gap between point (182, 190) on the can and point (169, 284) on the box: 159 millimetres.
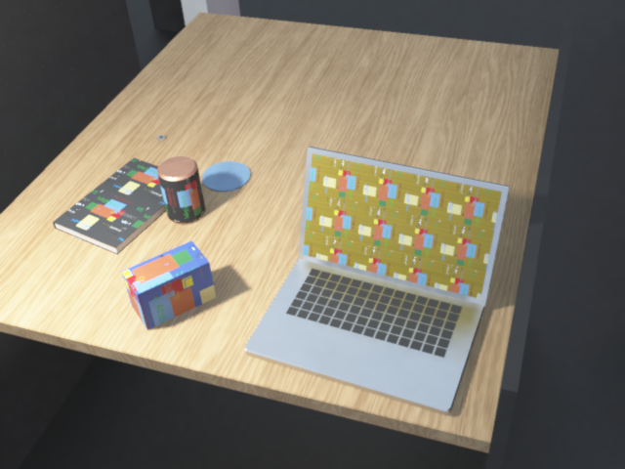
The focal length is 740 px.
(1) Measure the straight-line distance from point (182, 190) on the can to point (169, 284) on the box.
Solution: 159 millimetres
